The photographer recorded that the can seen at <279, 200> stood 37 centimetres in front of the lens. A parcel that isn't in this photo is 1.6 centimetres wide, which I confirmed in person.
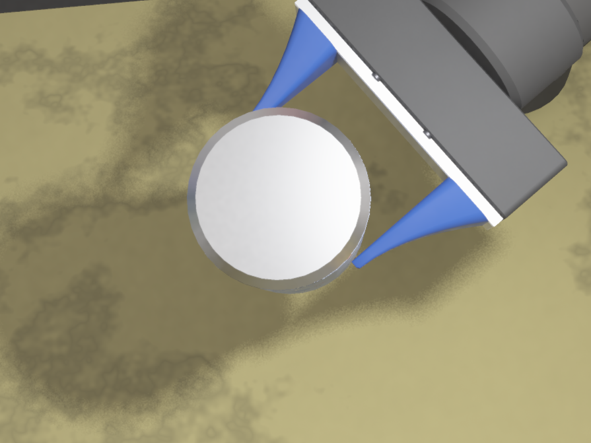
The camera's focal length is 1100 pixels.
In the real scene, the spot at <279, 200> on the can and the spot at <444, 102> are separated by 7.9 centimetres, point to point.
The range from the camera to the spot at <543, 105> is 67.2 centimetres.
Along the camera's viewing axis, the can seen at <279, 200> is 37 centimetres out.
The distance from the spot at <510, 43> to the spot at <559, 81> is 28.5 centimetres.
